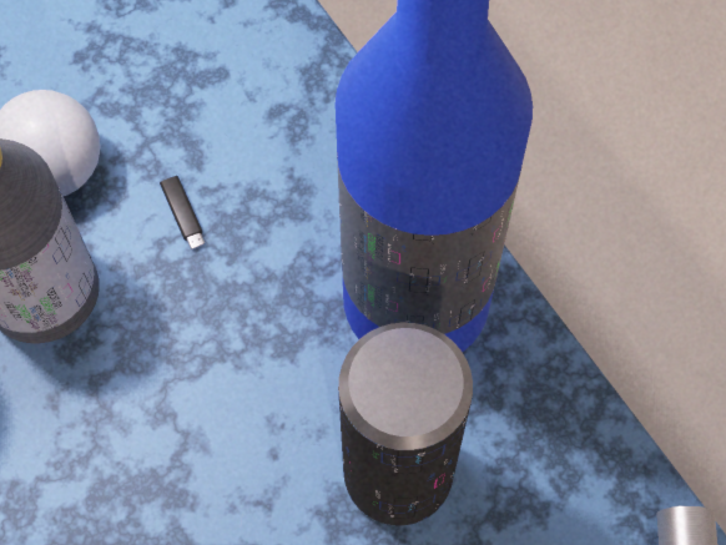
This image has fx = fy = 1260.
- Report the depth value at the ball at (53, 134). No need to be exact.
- 63cm
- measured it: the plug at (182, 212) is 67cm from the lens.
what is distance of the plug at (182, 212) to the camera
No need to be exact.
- 67cm
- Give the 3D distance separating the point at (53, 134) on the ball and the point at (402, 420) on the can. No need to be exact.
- 26cm
